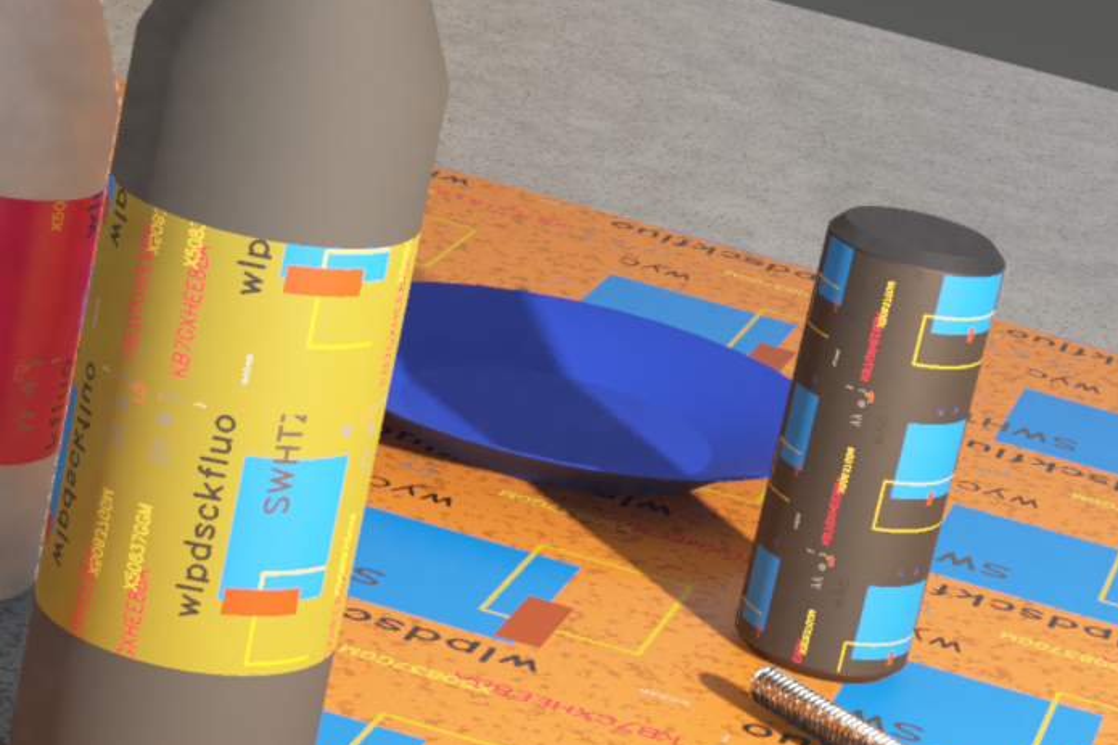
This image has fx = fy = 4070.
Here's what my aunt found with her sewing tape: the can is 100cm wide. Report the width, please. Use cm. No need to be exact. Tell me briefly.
About 5cm, going by the photo. Is 100cm a typo?

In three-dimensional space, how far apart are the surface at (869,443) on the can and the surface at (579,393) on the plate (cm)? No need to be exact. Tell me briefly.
Roughly 25cm in a straight line.

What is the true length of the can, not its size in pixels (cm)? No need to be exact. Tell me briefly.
Approximately 14cm.

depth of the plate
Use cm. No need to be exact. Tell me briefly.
Around 140cm.

